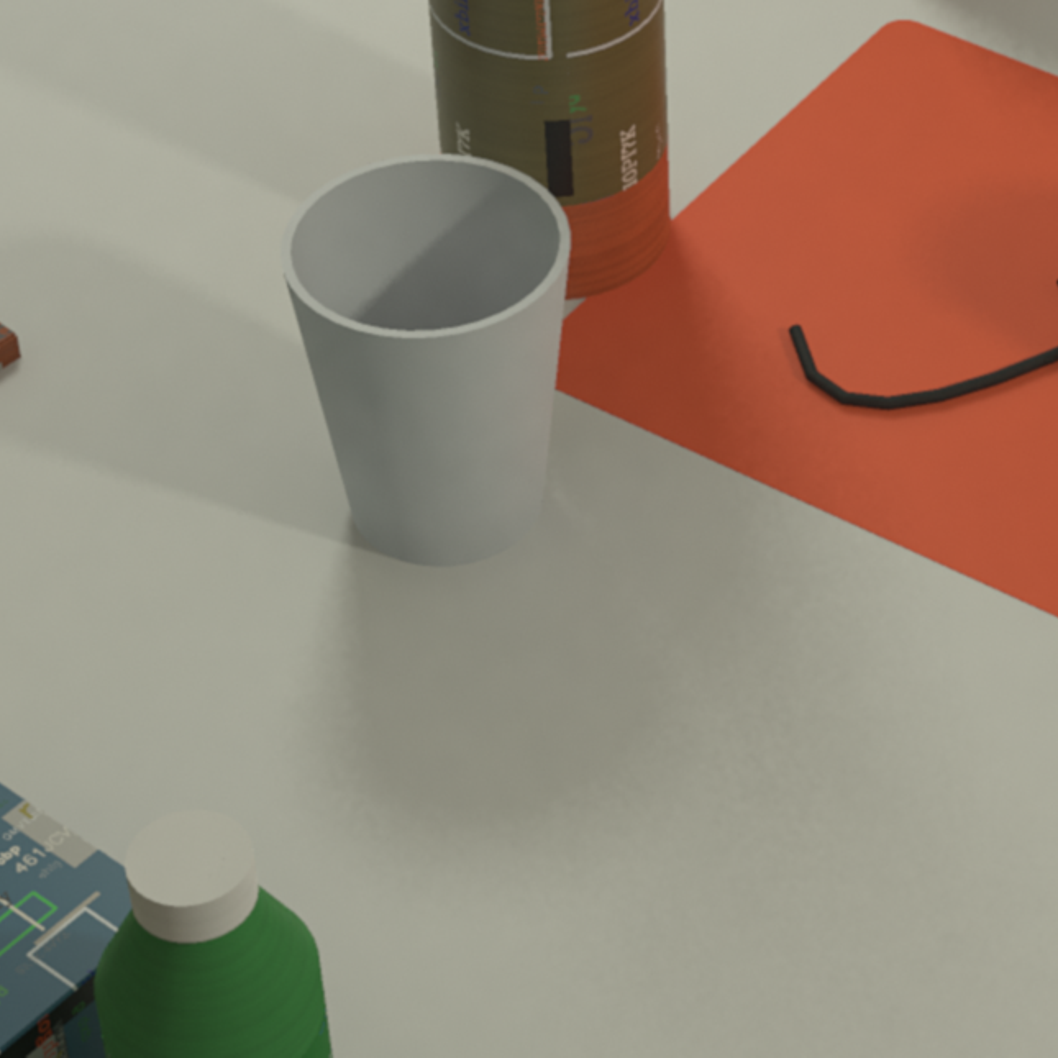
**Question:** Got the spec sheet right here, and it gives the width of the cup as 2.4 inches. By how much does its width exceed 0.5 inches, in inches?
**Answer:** 1.9

